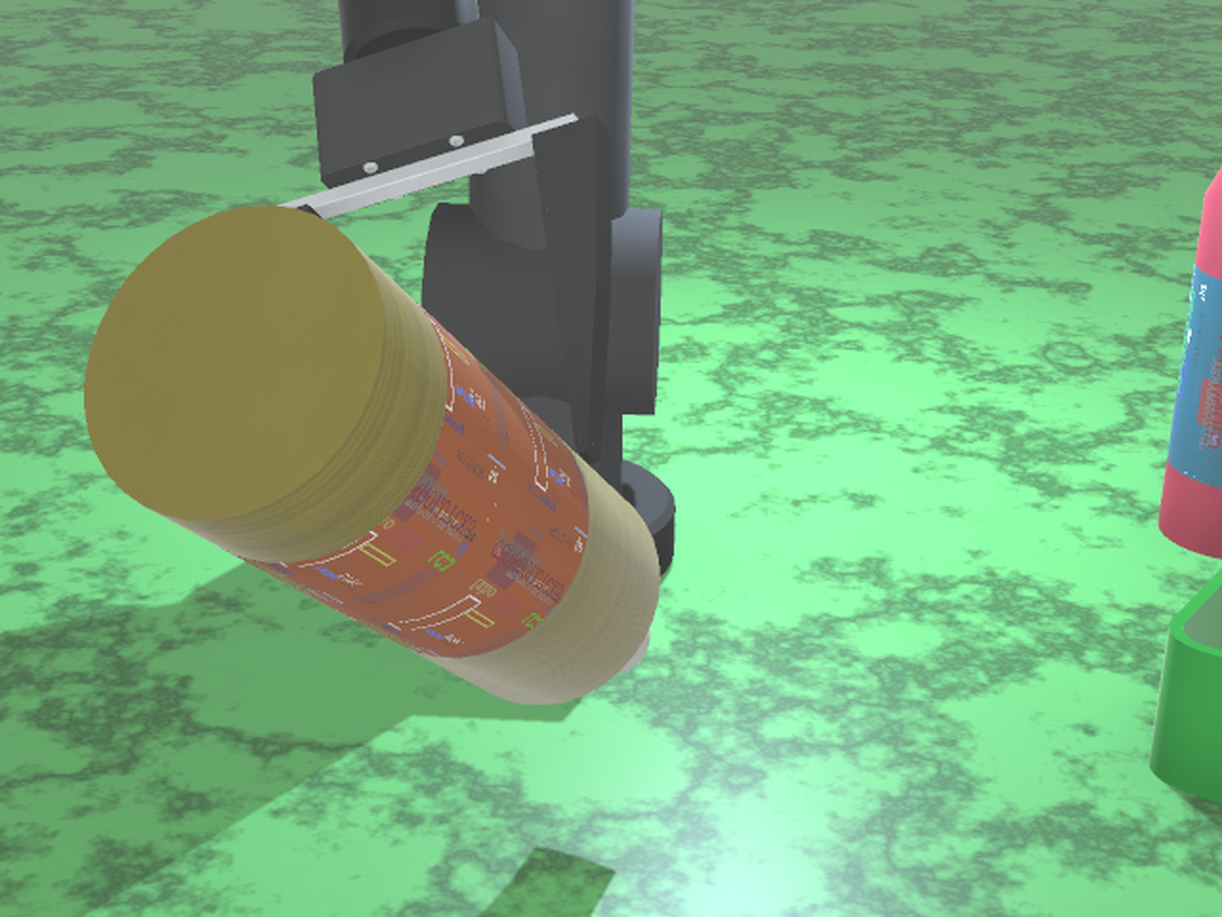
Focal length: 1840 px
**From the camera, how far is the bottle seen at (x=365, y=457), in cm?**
about 47cm

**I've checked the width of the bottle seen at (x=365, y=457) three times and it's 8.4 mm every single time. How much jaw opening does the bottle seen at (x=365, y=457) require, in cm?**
That 8.4 mm doesn't fit this picture. I'd estimate 8.4cm.

